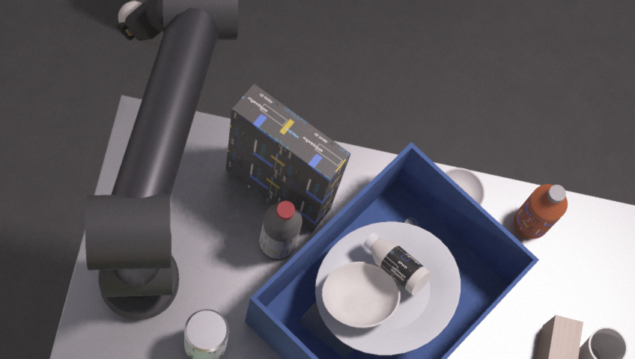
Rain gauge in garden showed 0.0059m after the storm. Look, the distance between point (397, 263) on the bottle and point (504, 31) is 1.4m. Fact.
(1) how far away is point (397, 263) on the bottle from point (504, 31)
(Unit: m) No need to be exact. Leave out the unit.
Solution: 1.4
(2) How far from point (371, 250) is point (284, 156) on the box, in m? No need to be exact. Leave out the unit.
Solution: 0.2
